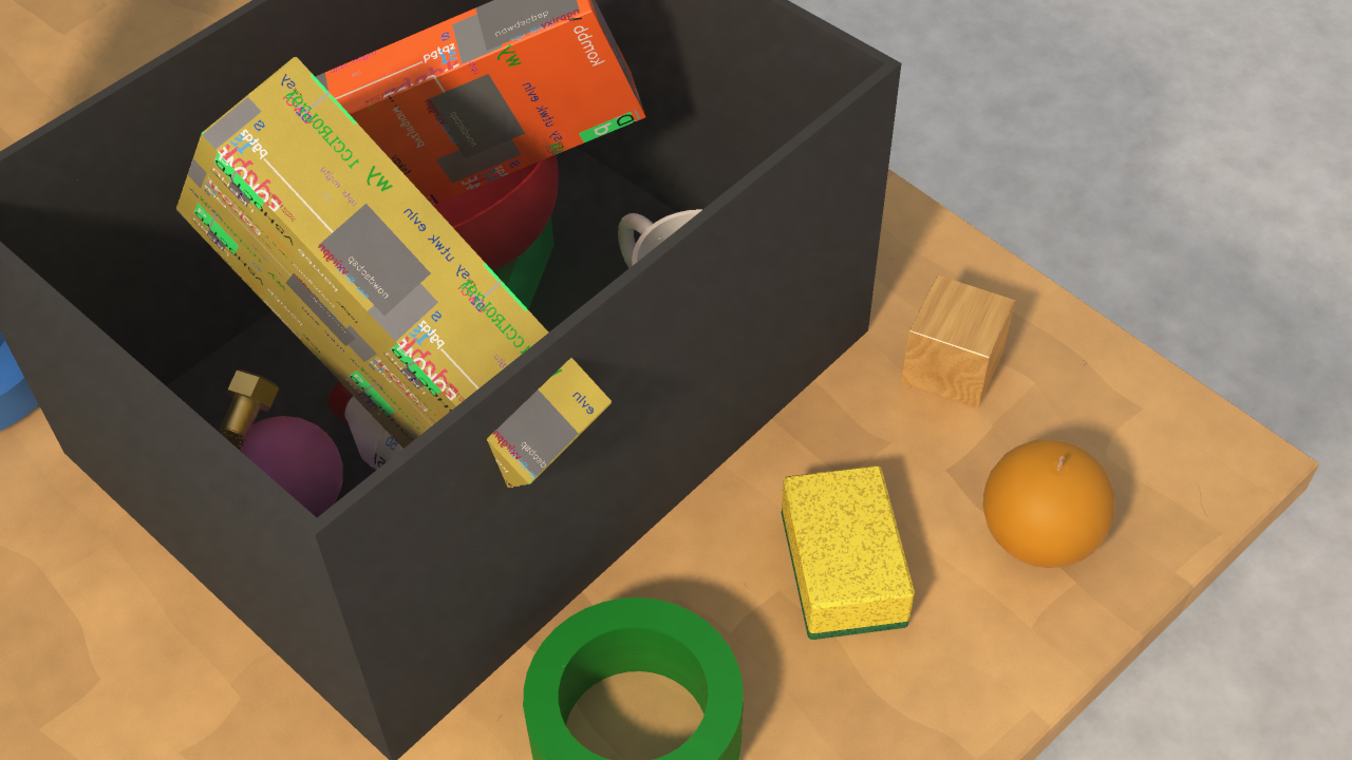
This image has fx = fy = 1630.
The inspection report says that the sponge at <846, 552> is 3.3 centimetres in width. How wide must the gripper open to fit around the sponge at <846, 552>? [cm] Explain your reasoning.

Physical size ≈ 3.3 cm (your figure)
So the width is 3.3 cm.
